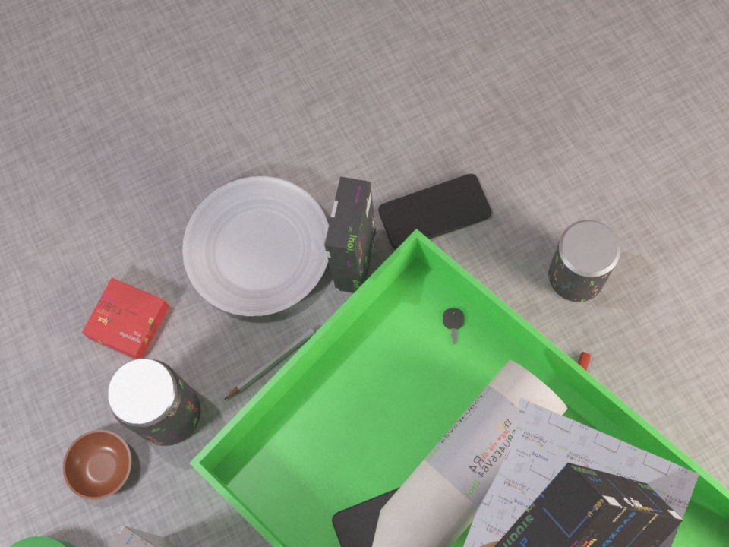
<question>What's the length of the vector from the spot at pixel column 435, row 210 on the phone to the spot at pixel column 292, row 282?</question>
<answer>Roughly 21.5 cm</answer>
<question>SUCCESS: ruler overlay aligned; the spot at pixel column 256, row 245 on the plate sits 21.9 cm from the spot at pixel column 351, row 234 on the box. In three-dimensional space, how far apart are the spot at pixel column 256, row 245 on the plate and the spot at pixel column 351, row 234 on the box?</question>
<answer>21.9 cm</answer>
